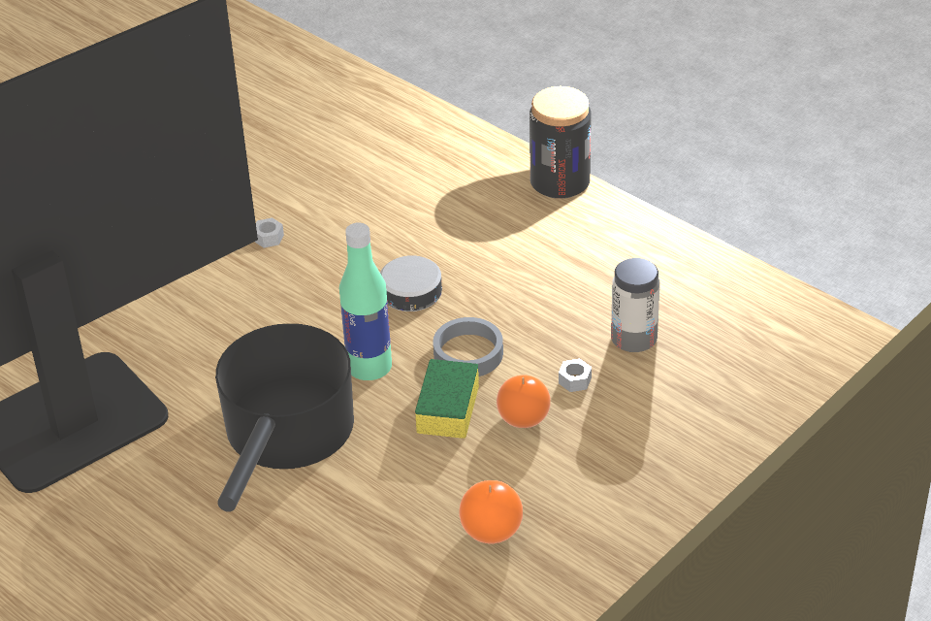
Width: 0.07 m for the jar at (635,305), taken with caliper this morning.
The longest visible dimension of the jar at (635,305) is 0.15 m.
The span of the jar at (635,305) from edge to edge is 0.07 m.
